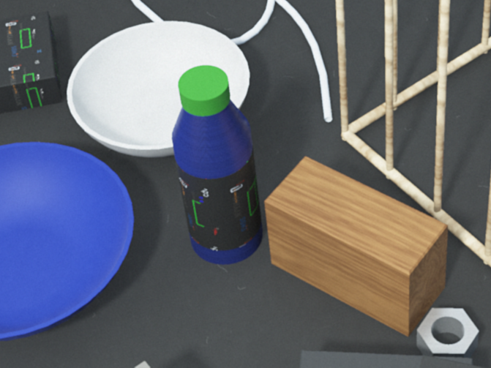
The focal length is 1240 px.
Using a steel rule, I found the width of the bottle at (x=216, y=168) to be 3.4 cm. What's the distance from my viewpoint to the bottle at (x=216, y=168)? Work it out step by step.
True size ≈ 3.4 cm (given)
Endpoints: (177, 171), (253, 157)
Size in pixels = sqrt((253 - 177)^2 + (171 - 157)^2) = 77 px
Depth = focal length * true size / size in pixels = 1240 * 3.4 / 77 = 54.8 cm
